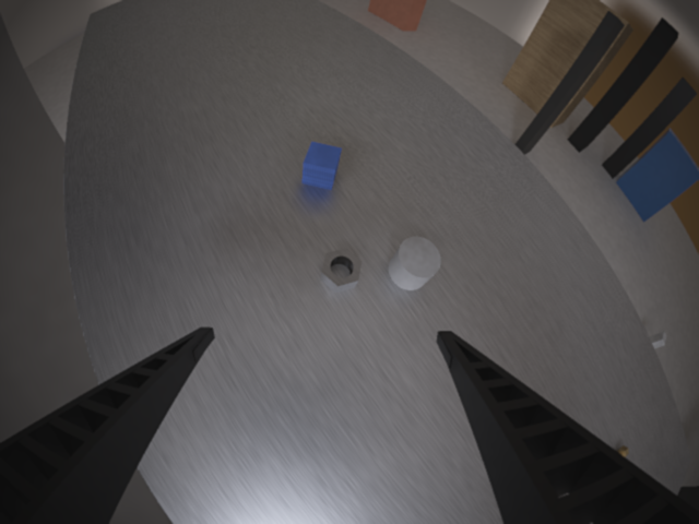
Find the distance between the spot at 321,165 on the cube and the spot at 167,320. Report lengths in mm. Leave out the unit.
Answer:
163
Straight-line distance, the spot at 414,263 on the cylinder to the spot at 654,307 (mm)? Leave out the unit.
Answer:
2617
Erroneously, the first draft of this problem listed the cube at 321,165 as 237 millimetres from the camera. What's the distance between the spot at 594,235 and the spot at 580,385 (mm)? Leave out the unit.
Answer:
1999
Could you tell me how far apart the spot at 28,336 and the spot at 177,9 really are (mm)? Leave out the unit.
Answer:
695
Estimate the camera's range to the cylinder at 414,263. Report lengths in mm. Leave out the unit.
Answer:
204
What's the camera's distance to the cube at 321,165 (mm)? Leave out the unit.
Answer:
227
